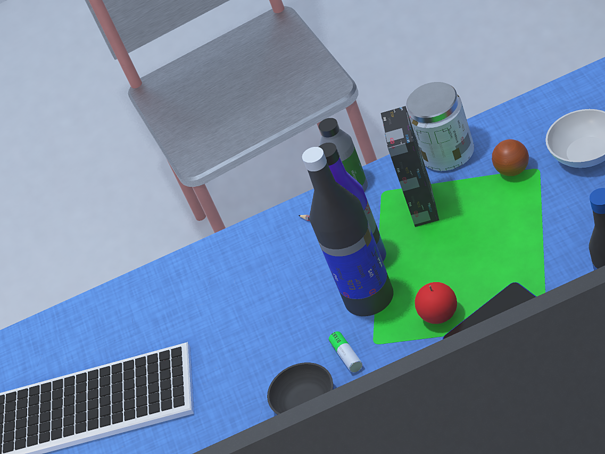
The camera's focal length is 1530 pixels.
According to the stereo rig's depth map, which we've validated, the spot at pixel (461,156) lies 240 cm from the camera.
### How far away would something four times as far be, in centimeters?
960 centimetres

